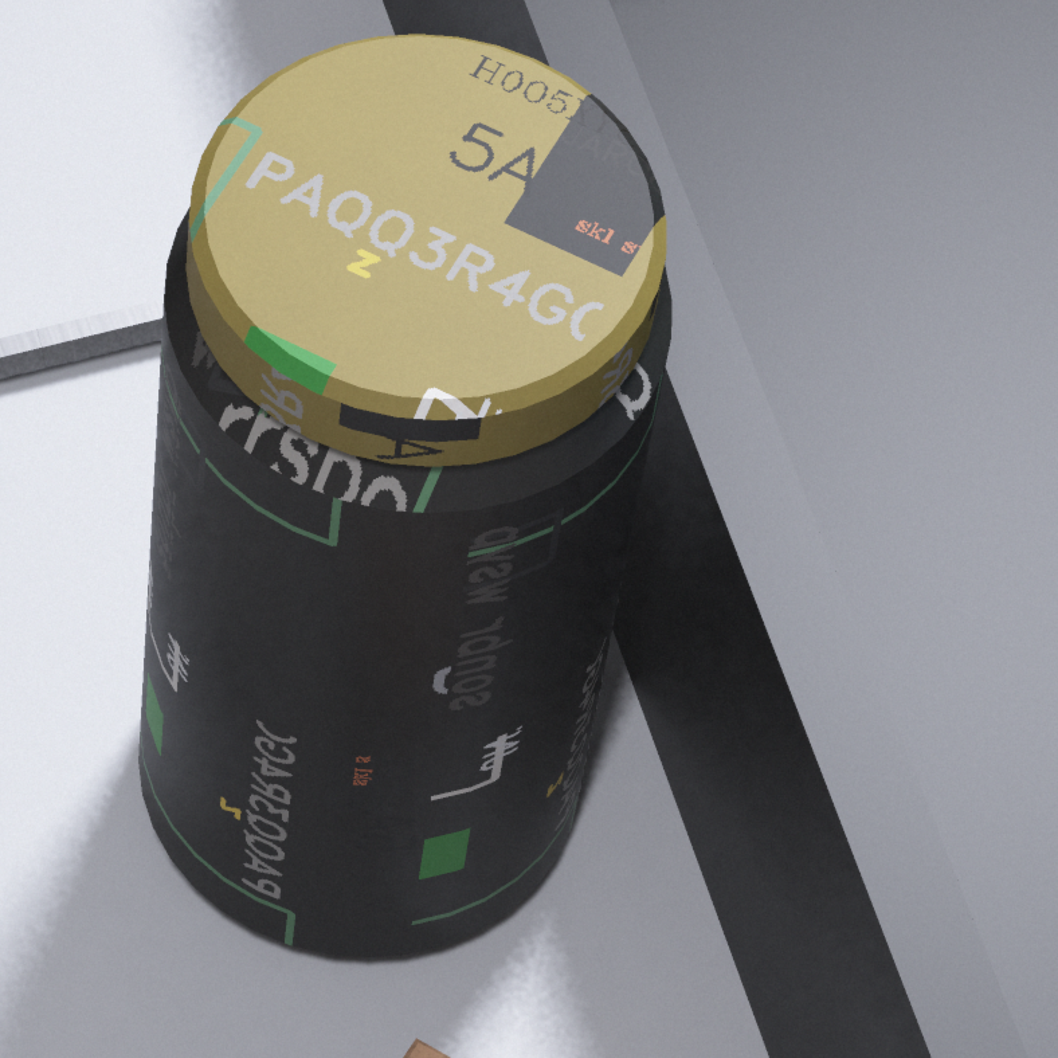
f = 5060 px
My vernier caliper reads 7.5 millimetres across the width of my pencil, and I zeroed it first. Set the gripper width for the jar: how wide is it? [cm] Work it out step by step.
Distance ~ 71.5 cm
Edge pixels: (153, 482), (636, 509)
Span in pixels = sqrt((636 - 153)**2 + (509 - 482)**2) = 484 px
Physical span = distance * span in pixels / focal length = 71.5 * 484 / 5060 = 6.8 cm
